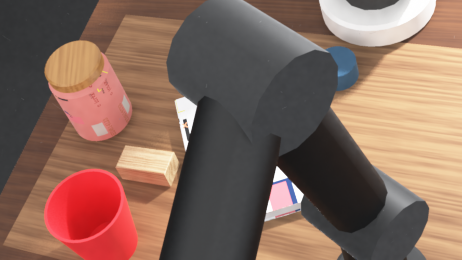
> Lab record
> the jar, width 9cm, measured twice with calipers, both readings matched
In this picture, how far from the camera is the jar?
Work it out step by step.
True span = 9.0 cm (from the question)
Edges: (60, 106), (115, 75)
Span in the image = sqrt((115 - 60)^2 + (106 - 75)^2) = 63 px
Focal length: about 870 px
Distance from the camera = focal length * true span / span in the image = 870 * 9.0 / 63 = 124.3 cm
